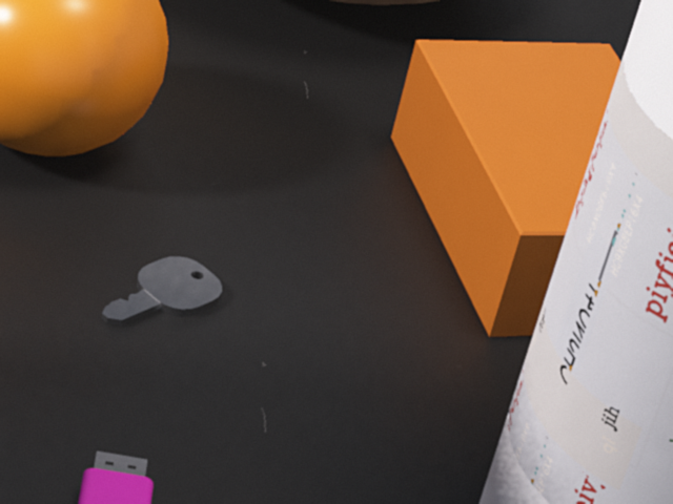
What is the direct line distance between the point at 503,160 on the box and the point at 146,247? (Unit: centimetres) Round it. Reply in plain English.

Just about 11 centimetres.

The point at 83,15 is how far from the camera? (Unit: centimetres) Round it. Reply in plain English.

Its depth is about 70 centimetres.

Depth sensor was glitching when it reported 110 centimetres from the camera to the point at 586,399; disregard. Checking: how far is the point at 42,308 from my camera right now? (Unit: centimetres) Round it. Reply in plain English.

68 centimetres, roughly.

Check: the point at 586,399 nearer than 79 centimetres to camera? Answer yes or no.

Yes

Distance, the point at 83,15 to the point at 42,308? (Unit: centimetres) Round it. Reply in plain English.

That's roughly 9 centimetres.

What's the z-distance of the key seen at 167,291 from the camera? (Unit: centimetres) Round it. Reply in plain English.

69 centimetres or so.

